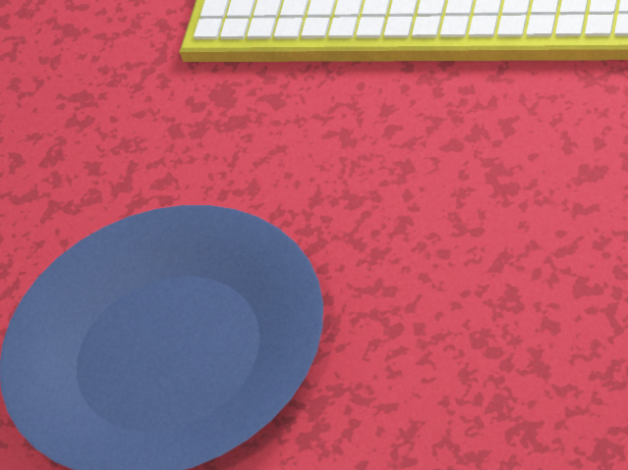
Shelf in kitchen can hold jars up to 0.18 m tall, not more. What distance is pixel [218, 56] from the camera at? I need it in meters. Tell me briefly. 1.55 m from the camera.
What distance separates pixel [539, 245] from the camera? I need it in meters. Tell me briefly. About 1.4 m.
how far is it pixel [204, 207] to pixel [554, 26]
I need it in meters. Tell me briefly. Estimated: 0.25 m.
